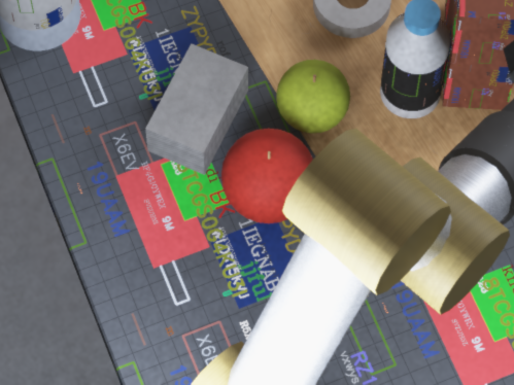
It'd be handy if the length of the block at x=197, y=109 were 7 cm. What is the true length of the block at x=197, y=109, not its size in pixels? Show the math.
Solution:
Depth ≈ 179.0 cm
Edges: (170, 160), (224, 56)
Apparent size = √((224 − 170)² + (160 − 56)²) = 117 px
Focal length ≈ 2030 px
Actual size = depth × apparent size ÷ focal length = 179.0 × 117 ÷ 2030 = 10.3 cm
